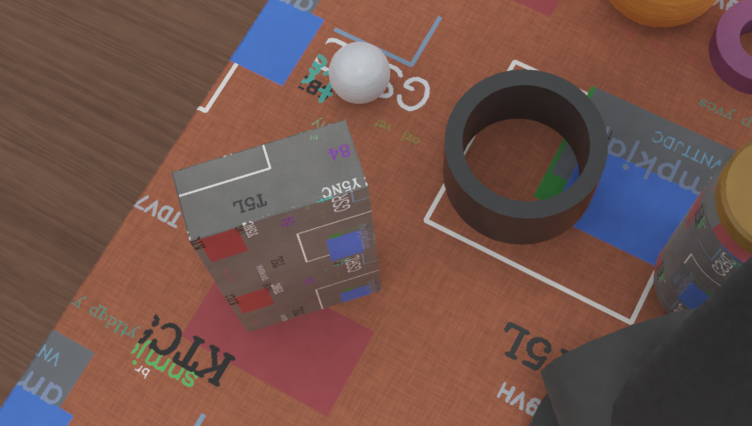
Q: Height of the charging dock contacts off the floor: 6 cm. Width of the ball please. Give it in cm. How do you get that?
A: Depth ≈ 68.1 cm
Opposite edges: (329, 72), (389, 72)
Size in pixels = 389 − 329 = 60 px
Focal length ≈ 1070 px
Actual size = depth × size in pixels ÷ focal length = 68.1 × 60 ÷ 1070 = 3.8 cm
